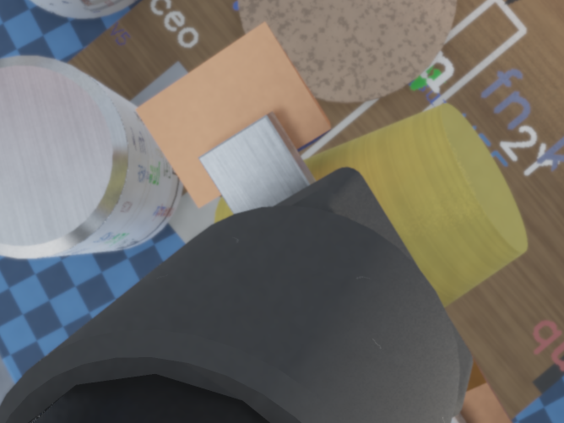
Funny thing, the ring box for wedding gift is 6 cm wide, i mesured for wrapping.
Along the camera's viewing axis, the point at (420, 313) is 18 cm out.
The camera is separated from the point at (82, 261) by 42 cm.
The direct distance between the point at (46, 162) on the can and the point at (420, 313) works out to 16 cm.
